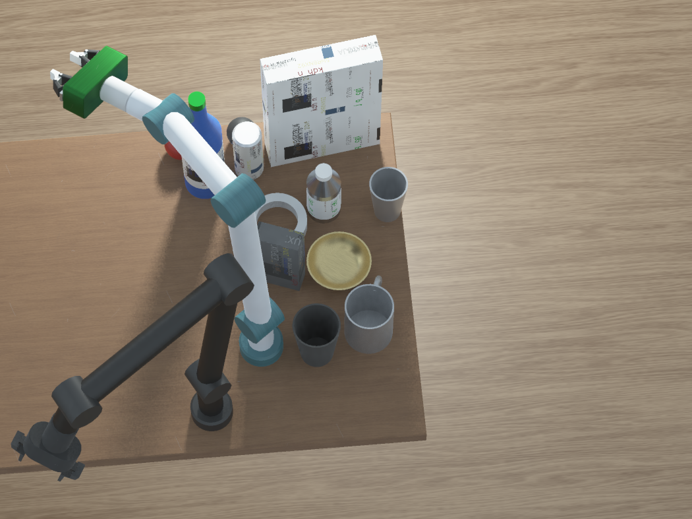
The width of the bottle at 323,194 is 0.2 ft.
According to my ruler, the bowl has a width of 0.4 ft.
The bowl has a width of 0.4 ft.
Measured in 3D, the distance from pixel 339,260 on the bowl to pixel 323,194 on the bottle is 0.5 ft.
